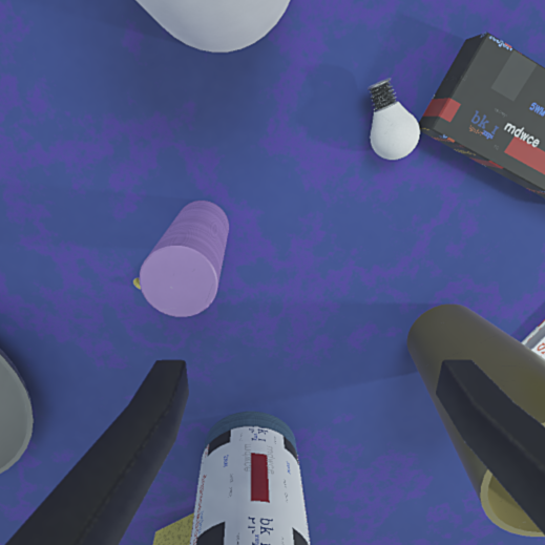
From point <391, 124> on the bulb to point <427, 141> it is 4 centimetres.
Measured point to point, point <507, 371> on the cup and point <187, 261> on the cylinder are 15 centimetres apart.
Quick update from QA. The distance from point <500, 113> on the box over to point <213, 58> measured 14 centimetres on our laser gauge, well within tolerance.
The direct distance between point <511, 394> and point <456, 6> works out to 18 centimetres.
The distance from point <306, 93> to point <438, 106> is 6 centimetres.
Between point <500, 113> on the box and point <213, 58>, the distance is 14 centimetres.
